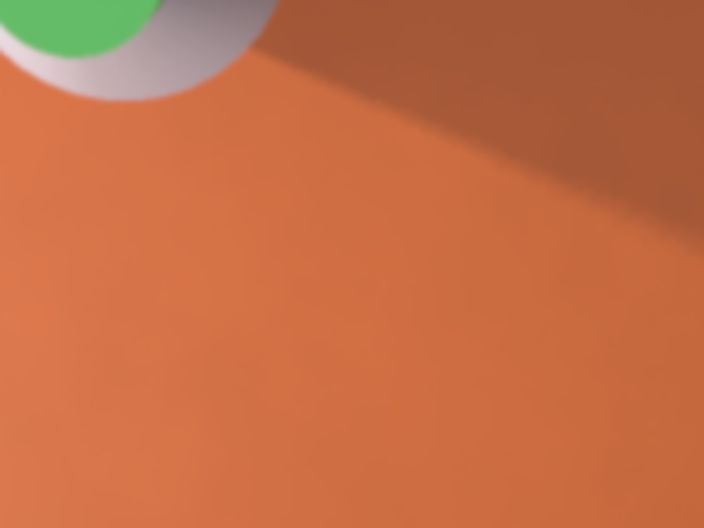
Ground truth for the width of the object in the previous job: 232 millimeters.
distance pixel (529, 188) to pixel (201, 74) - 141 millimeters
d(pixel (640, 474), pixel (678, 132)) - 102 millimeters
